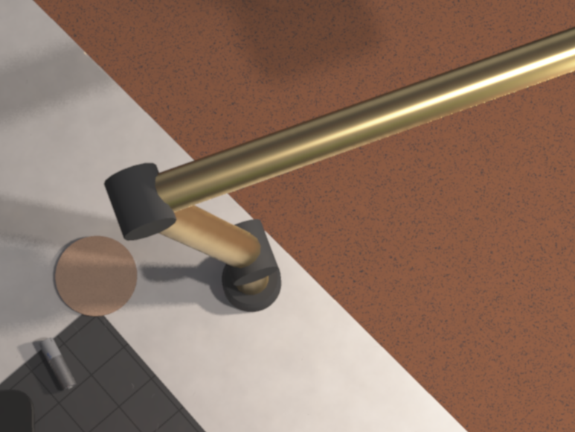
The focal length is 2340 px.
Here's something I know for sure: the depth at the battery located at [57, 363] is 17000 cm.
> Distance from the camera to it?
About 284 cm, going by the photo. Is 17000 cm a typo?
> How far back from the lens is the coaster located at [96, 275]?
288 cm
